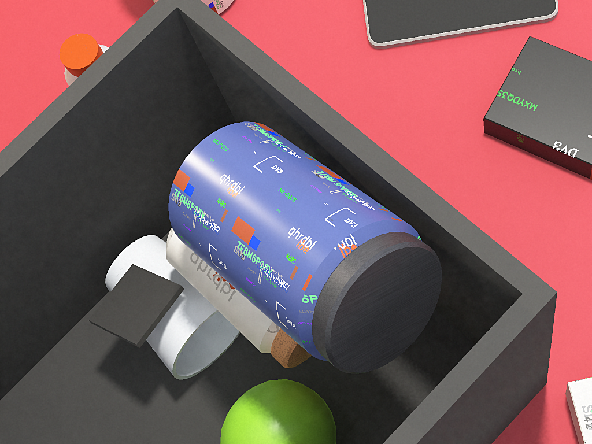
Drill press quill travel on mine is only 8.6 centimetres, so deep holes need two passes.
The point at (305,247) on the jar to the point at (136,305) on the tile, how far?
22.5 centimetres

